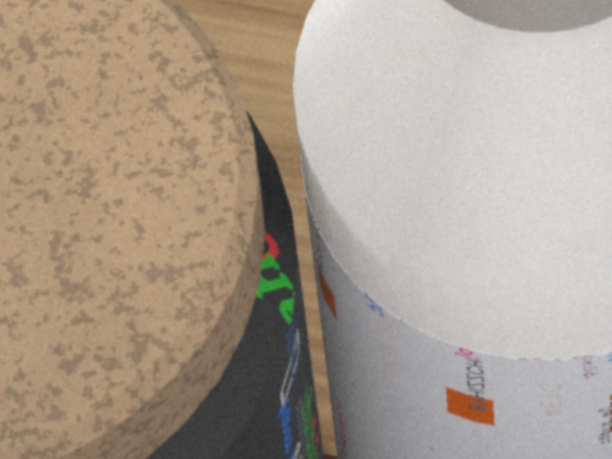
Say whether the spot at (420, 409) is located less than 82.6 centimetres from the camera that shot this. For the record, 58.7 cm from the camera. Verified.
yes
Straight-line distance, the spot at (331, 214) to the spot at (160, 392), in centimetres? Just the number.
4
